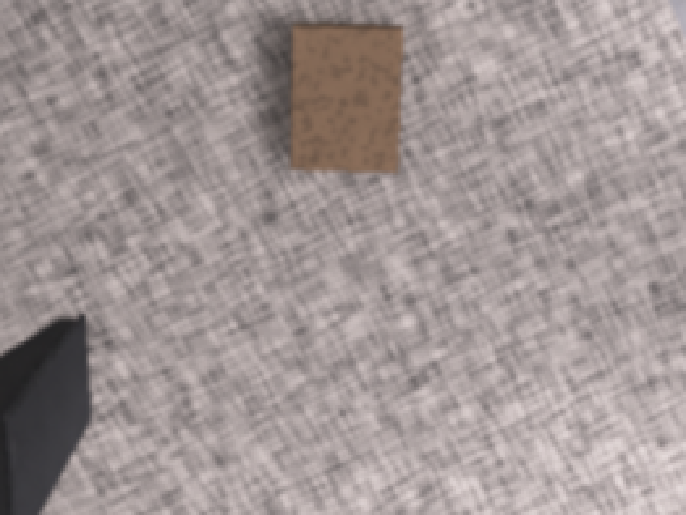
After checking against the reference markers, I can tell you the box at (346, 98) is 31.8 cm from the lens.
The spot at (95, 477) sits 39.1 cm from the camera.
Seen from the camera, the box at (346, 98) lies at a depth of 31.8 cm.
